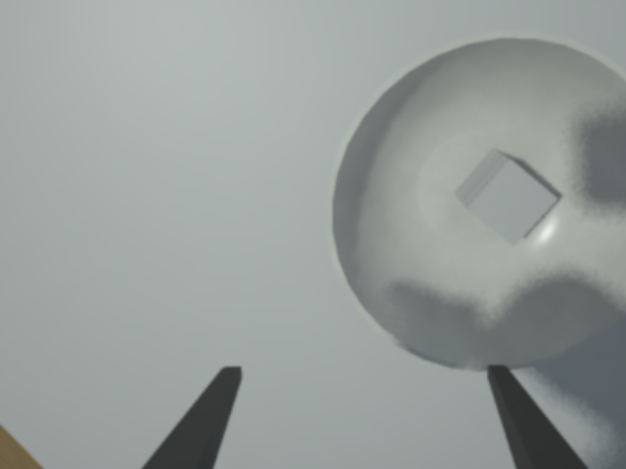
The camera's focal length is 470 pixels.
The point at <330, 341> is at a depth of 29.5 centimetres.
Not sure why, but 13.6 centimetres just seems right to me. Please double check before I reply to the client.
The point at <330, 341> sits 29.5 centimetres from the camera.
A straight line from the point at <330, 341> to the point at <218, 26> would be 18.8 centimetres long.
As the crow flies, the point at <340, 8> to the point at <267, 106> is 6.3 centimetres.
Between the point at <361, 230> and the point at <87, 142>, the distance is 15.4 centimetres.
